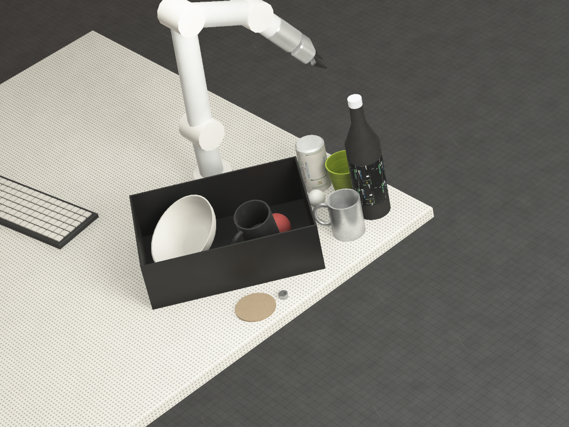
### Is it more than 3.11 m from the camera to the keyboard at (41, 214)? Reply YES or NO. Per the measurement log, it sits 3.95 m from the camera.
YES

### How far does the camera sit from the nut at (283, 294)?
about 3.61 m

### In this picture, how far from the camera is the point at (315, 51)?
about 3.97 m

